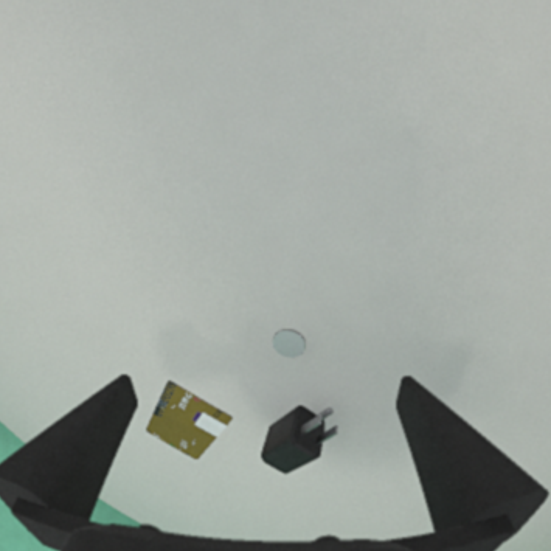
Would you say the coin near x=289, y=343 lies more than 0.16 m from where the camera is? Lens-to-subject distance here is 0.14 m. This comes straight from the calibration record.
nope

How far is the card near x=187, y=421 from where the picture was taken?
0.18 m

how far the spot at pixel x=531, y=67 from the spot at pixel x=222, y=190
0.12 m

